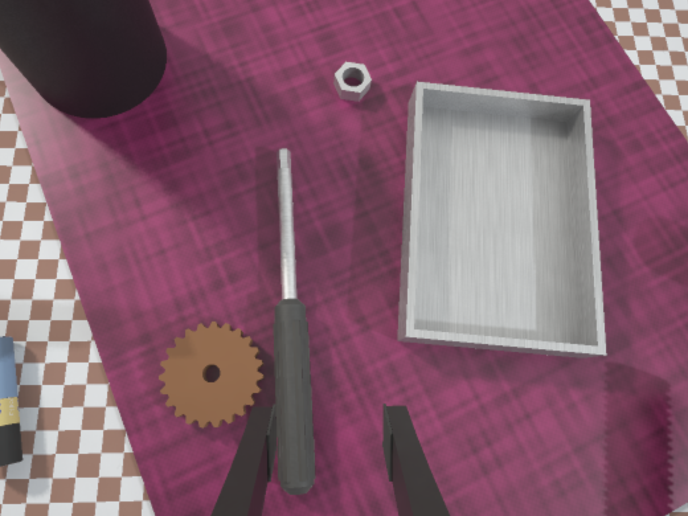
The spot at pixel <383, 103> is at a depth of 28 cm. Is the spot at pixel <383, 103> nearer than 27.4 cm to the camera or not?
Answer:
no
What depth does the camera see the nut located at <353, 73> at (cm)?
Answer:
27.9 cm
